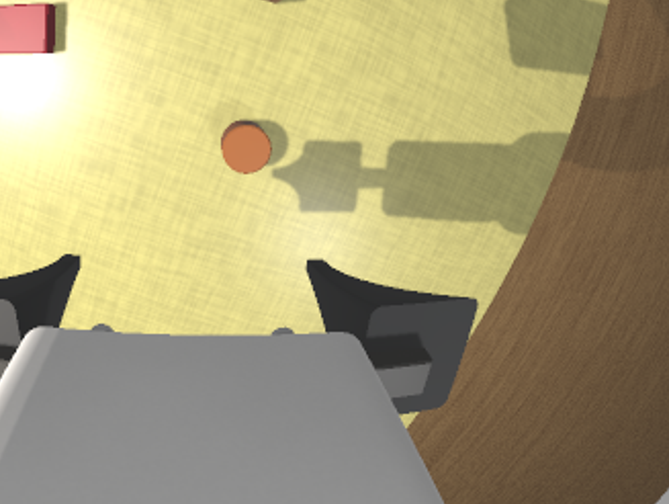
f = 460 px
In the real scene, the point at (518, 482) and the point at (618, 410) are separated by 22.2 inches, point to point.
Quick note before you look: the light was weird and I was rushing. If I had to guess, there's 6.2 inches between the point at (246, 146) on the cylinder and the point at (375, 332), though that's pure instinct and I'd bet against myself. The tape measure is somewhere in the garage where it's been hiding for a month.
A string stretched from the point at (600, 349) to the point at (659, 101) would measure 34.4 inches.
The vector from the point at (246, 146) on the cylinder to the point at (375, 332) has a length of 6.7 inches.
